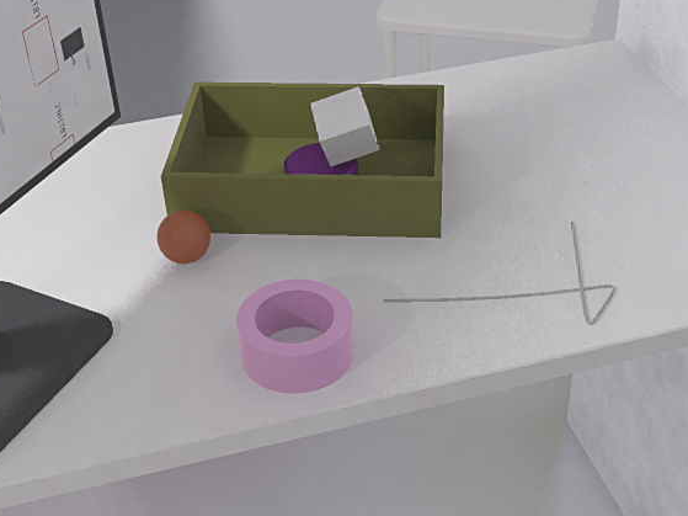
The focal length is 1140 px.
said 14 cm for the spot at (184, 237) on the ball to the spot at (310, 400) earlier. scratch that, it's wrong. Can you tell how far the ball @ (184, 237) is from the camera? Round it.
Around 119 cm
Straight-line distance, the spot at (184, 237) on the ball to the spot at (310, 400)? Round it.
Around 24 cm
